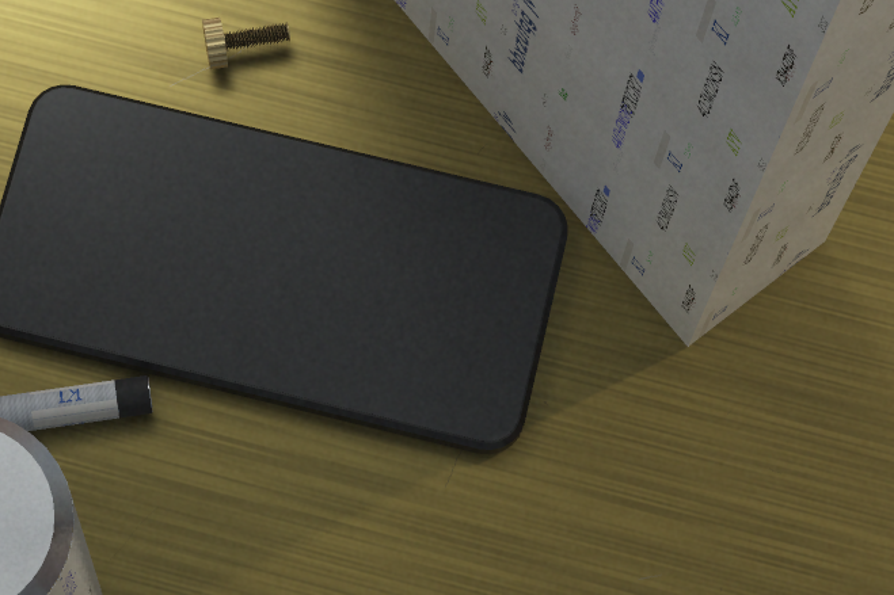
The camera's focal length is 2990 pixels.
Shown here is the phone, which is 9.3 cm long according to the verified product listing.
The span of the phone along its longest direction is 9.3 cm.
